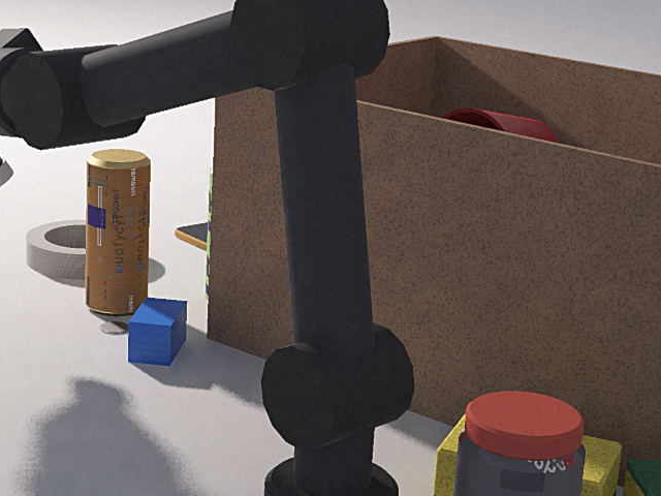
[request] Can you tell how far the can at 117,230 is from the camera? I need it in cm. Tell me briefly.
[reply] Depth: 123.2 cm.
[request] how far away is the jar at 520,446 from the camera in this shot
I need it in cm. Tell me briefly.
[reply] Close to 82.3 cm.
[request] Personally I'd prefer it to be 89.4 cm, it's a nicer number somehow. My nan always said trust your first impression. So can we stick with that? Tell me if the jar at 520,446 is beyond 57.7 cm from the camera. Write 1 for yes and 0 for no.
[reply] 1
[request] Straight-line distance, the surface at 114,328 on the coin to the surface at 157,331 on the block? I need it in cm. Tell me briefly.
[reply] Around 8.6 cm, point to point.
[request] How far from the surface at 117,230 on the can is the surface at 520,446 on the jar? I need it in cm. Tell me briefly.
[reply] Approximately 51 cm.
